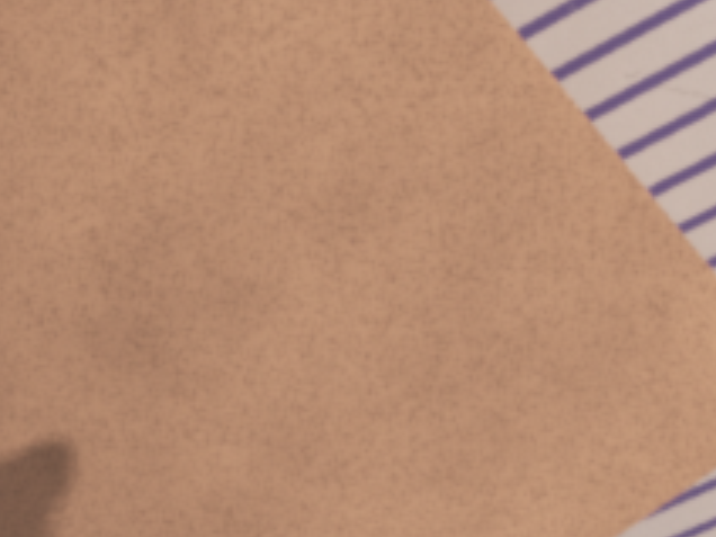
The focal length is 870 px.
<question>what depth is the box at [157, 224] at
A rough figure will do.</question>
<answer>That's 20 cm.</answer>
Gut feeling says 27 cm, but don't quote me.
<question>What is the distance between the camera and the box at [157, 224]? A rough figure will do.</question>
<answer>It's 20 cm away.</answer>
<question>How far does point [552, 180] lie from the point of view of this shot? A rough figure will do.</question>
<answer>21 cm or so.</answer>
